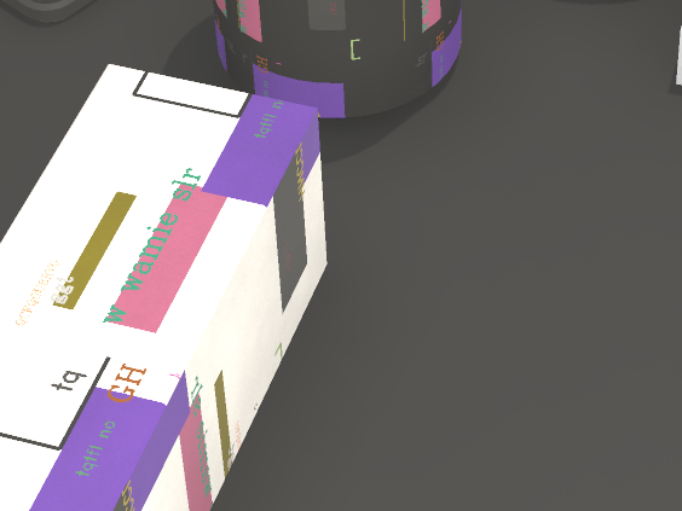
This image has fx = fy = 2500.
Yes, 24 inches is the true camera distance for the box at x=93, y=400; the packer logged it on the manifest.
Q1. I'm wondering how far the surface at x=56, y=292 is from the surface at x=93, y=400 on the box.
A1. 1.5 inches

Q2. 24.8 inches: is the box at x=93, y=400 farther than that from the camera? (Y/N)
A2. N

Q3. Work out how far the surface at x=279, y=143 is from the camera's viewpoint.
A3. 26.4 inches

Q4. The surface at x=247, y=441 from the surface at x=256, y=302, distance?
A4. 1.6 inches

